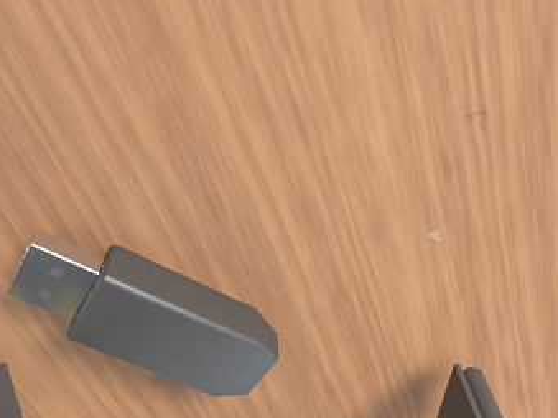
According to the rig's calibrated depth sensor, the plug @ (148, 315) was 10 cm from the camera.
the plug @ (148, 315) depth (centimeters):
10
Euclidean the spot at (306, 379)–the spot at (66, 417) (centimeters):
5
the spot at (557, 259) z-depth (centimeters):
11
